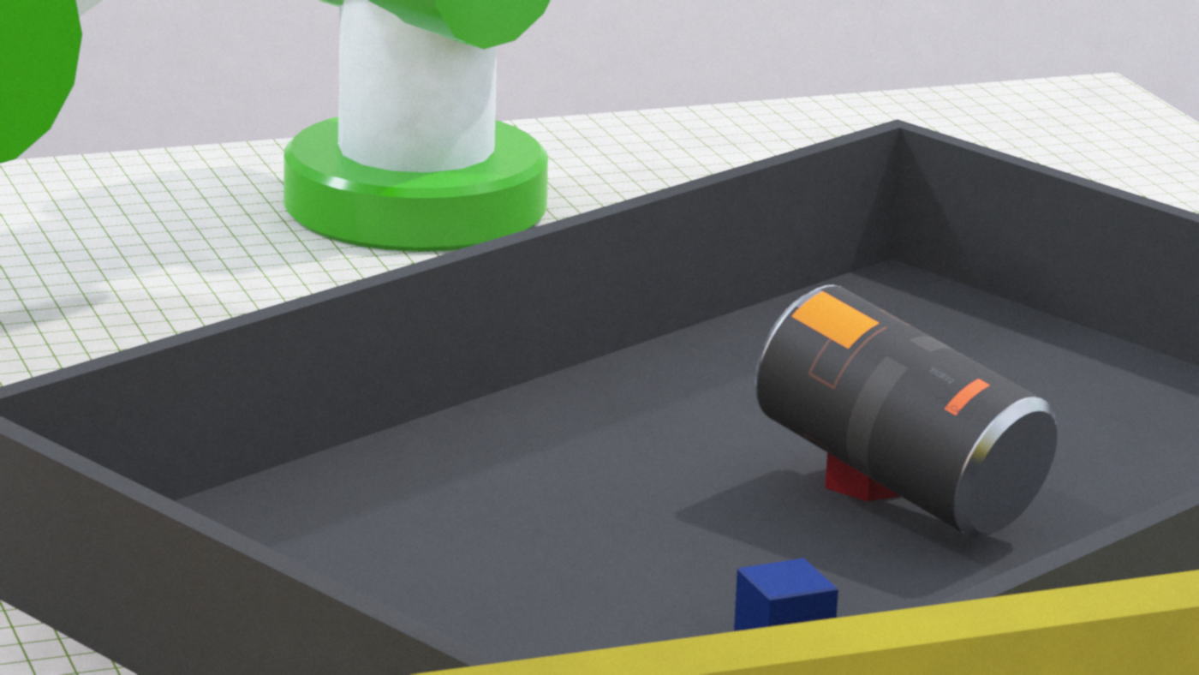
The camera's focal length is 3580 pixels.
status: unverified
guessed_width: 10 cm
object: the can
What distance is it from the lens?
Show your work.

Actual span ≈ 6.5 cm
Edge pixels: (867, 475), (942, 344)
Apparent span = √((942 - 867)² + (475 - 344)²) = 151 px
Distance from the camera = focal length × actual span / apparent span = 3580 × 6.5 / 151 = 154.1 cm
